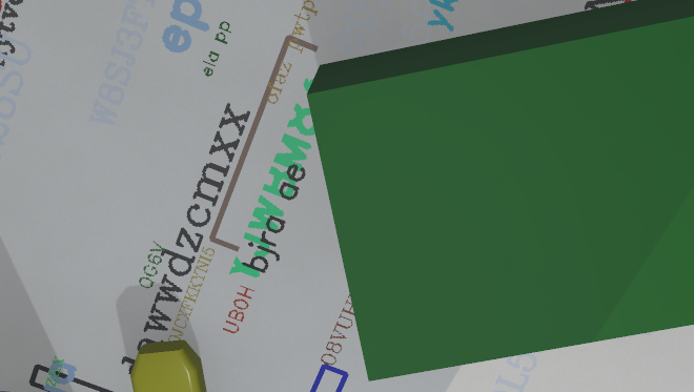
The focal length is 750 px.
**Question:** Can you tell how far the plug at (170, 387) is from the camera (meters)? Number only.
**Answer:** 0.198

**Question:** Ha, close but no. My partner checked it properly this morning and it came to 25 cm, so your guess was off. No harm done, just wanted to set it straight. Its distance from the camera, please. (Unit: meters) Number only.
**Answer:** 0.25

